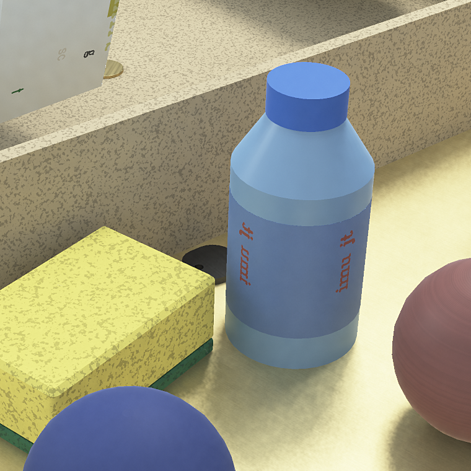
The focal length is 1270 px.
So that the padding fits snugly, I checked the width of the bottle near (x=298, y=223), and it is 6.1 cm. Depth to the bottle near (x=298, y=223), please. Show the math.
Actual span ≈ 6.1 cm (given)
Edge pixels: (229, 211), (369, 219)
Span in pixels = √((369 − 229)² + (219 − 211)²) = 140 px
Depth = focal length × actual span ÷ span in pixels = 1270 × 6.1 ÷ 140 = 55.3 cm
